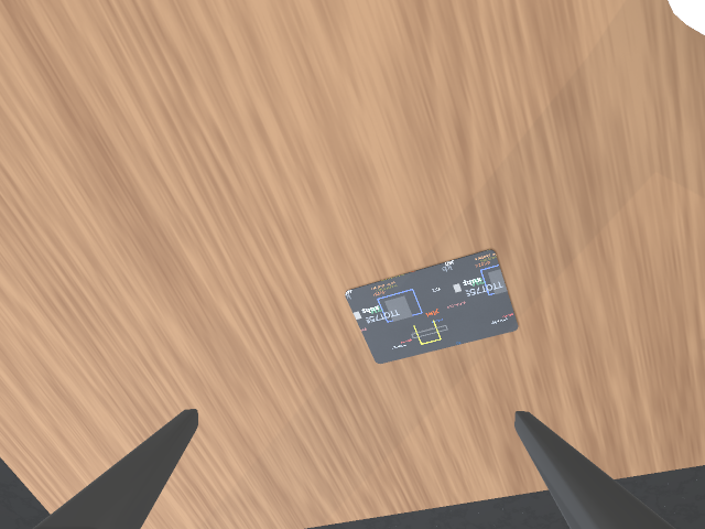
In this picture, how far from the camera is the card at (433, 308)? Around 31.5cm.
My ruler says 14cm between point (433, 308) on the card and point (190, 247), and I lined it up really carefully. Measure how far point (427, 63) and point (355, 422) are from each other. It comes to 22.3cm.
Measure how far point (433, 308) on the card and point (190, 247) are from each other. The stated value is 14cm.
